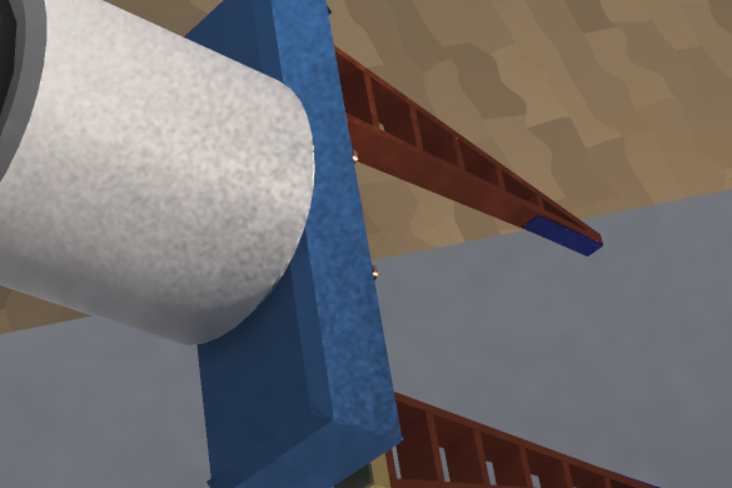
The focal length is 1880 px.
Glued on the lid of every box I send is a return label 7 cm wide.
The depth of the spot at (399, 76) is 244 cm.
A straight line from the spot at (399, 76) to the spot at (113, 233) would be 207 cm long.
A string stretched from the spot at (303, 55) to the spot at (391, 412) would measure 10 cm.
